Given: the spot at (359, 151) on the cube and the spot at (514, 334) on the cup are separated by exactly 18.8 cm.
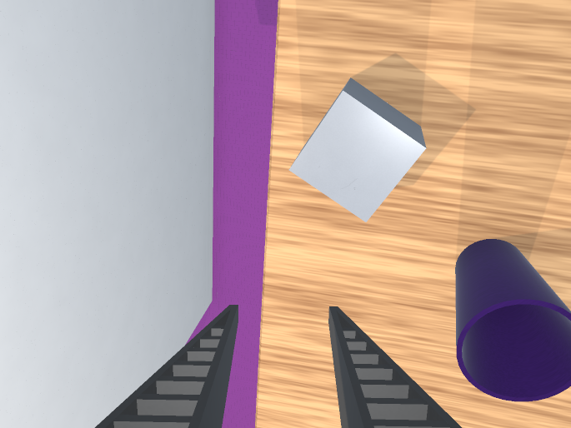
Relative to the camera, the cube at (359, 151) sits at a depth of 33.8 cm.
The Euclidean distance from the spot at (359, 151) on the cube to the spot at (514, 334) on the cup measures 18.8 cm.
